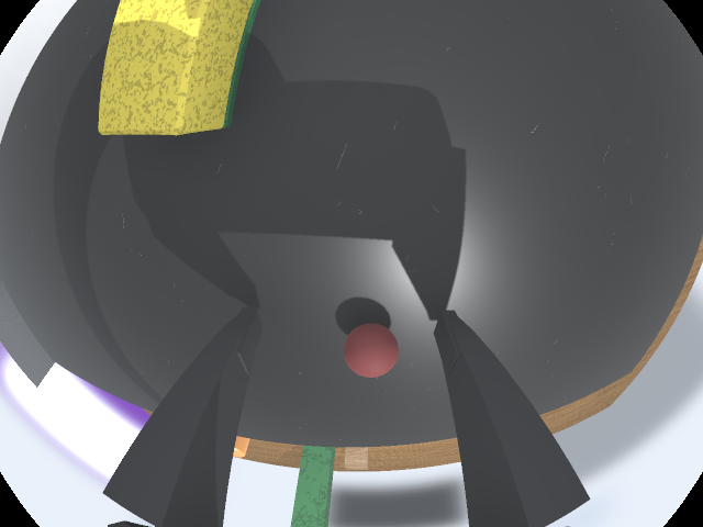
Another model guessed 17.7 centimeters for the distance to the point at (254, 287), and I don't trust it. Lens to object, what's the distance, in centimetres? 14.9 centimeters
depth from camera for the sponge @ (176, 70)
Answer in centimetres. 5.4 centimeters
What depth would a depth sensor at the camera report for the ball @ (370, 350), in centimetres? 13.2 centimeters
